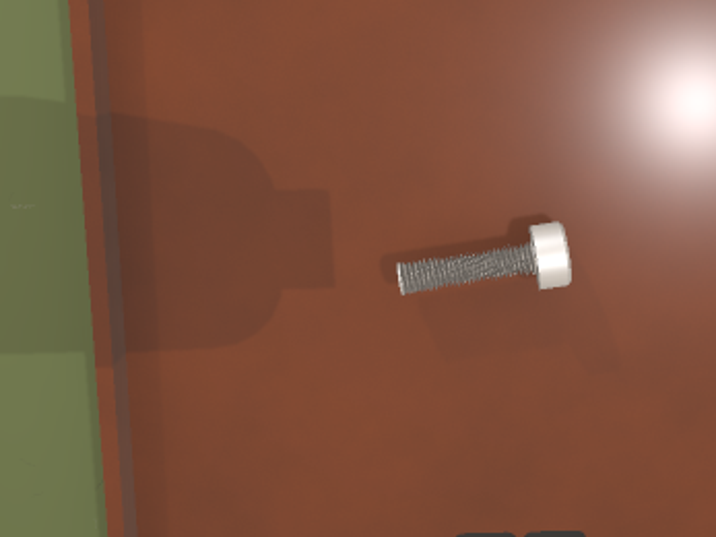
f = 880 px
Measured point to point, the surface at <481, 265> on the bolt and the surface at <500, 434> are 7.5 centimetres apart.
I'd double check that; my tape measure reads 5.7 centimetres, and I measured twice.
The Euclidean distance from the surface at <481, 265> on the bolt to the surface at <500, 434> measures 5.7 centimetres.
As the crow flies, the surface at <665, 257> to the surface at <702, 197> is 1.9 centimetres.
